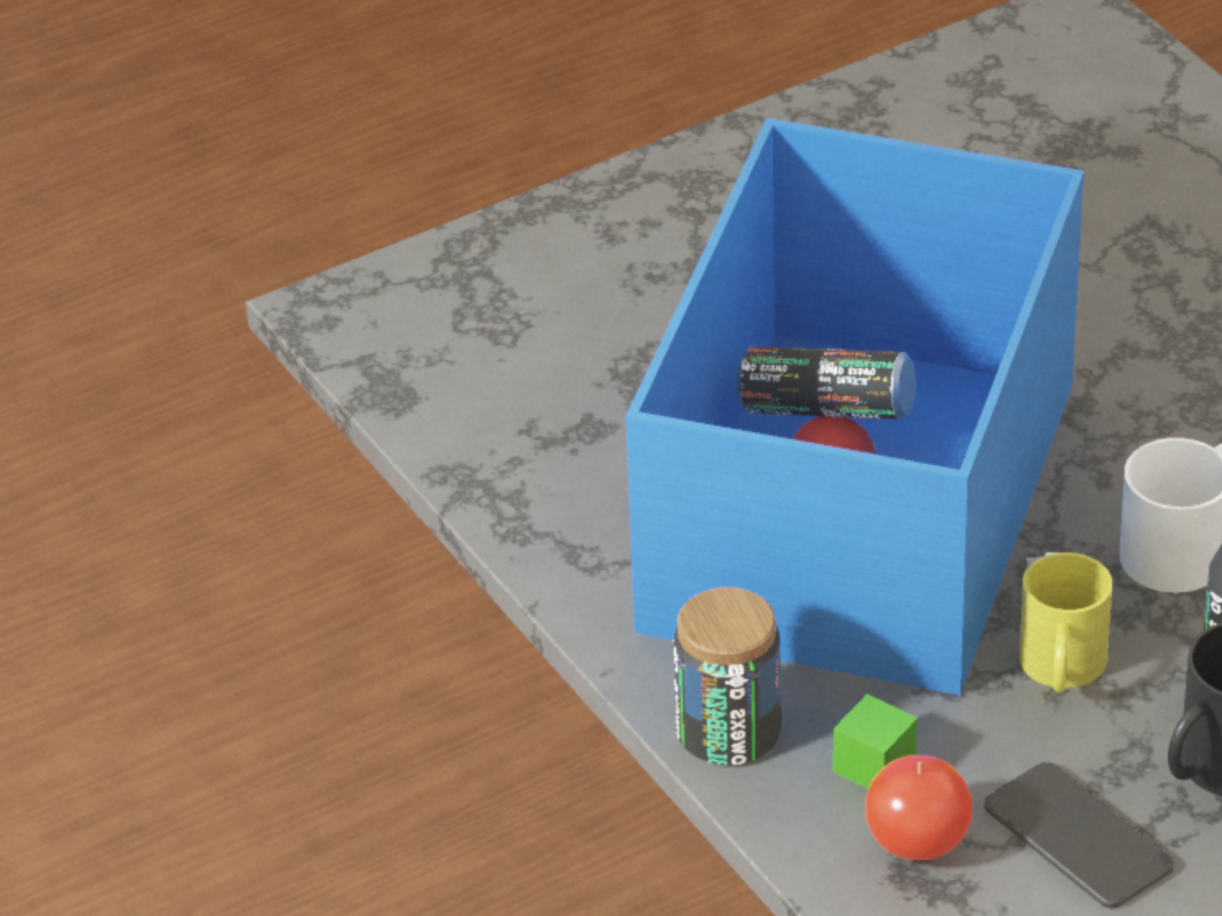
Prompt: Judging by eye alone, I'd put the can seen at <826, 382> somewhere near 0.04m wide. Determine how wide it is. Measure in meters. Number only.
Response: 0.05

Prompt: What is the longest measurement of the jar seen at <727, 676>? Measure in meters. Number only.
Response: 0.13

